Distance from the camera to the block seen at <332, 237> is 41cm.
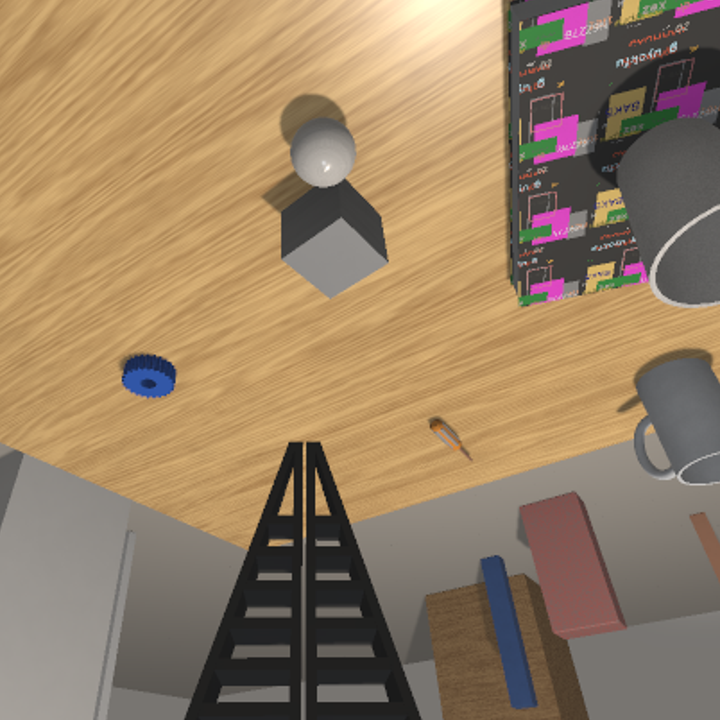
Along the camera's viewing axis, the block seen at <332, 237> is 41cm out.
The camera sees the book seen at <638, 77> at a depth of 37cm.
